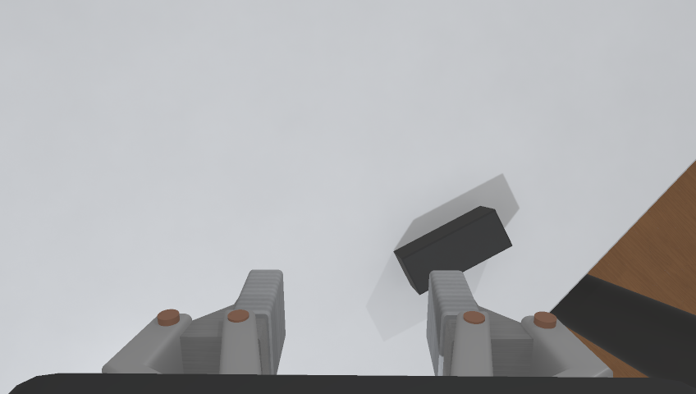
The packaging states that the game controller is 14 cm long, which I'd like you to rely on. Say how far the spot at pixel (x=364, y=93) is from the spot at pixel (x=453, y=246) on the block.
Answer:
12.5 cm
